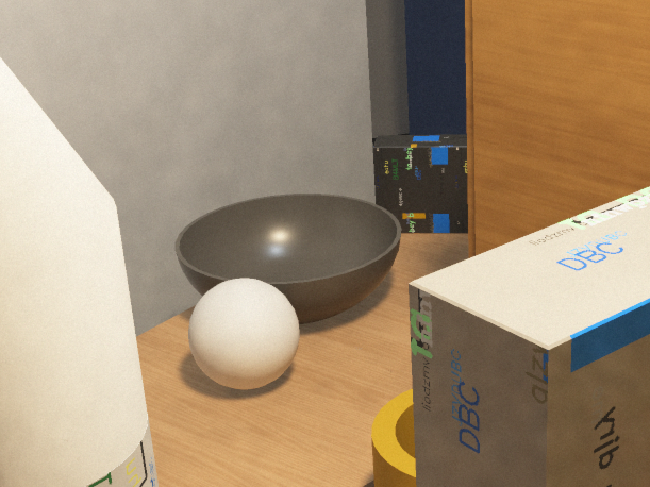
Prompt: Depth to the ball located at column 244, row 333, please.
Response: 708 mm

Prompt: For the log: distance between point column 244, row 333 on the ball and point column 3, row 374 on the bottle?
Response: 349 mm

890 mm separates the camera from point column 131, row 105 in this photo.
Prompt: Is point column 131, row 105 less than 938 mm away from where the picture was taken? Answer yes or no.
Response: yes

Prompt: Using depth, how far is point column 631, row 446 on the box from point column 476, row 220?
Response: 280 mm

